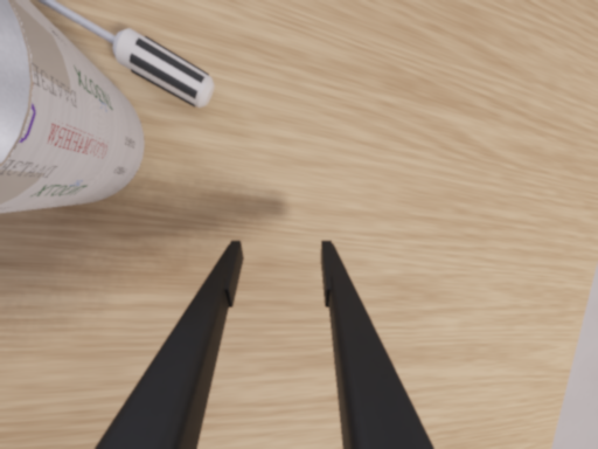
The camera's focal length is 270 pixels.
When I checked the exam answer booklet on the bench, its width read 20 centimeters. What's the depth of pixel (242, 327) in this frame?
19.5 centimeters

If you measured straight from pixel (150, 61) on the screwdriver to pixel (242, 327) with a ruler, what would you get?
17.2 centimeters

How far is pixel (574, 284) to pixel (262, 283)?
33.8 centimeters

